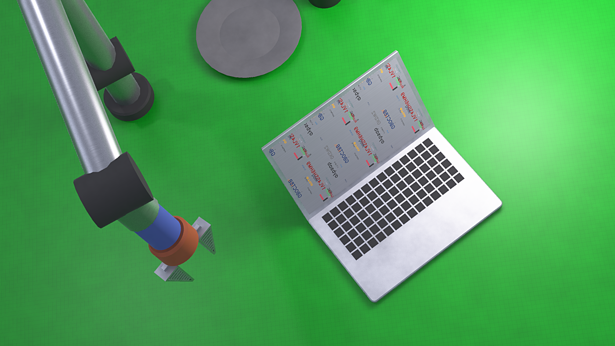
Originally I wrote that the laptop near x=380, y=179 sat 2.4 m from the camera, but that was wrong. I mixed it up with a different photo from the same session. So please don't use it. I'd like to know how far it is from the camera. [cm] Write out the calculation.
Physical size: about 31.4 cm
Opposite edges: (313, 228), (442, 135)
Size in the image = sqrt((442 - 313)^2 + (228 - 135)^2) = 159 px
Focal length: about 1010 px
Distance from the camera = focal length * physical size / size in the image = 1010 * 31.4 / 159 = 199.5 cm
